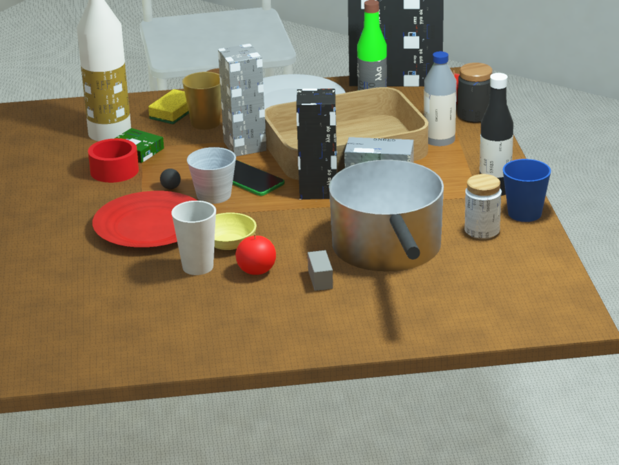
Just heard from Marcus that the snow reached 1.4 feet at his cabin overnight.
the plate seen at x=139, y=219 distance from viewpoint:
9.5 feet
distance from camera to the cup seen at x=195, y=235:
8.8 feet
